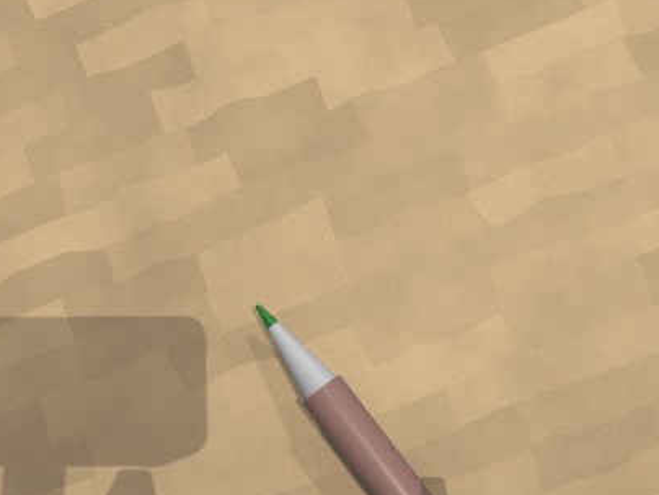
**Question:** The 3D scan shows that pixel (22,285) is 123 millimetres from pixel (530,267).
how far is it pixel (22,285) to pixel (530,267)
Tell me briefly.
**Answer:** Straight line: 123 millimetres.

